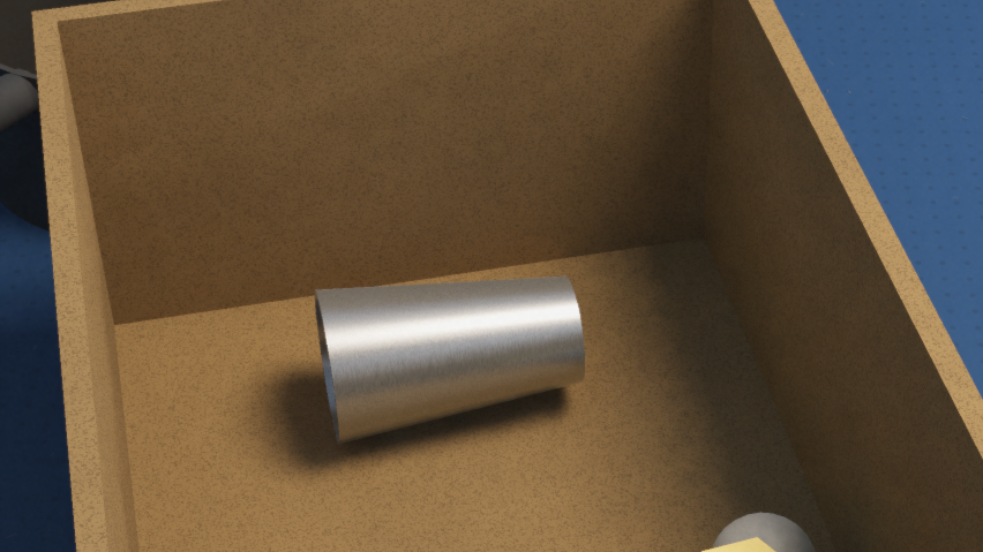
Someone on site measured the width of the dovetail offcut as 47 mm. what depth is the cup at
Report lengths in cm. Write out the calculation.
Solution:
Real size ≈ 5.5 cm
Endpoints: (441, 284), (463, 411)
Apparent size = sqrt((463 - 441)^2 + (411 - 284)^2) = 129 px
Focal length ≈ 2270 px
Depth = focal length * real size / apparent size = 2270 * 5.5 / 129 = 96.8 cm
